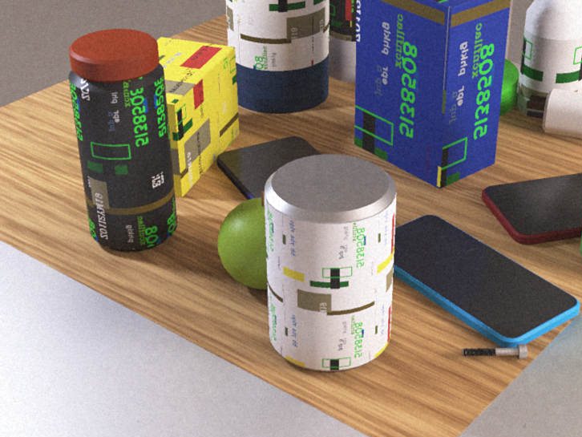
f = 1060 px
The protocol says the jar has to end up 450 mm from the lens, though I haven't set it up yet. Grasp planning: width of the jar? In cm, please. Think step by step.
Distance ≈ 70.2 cm
Edge pixels: (77, 145), (169, 135)
Size in the image = sqrt((169 - 77)^2 + (145 - 135)^2) = 93 px
Physical size = distance * size in the image / focal length = 70.2 * 93 / 1060 = 6.2 cm
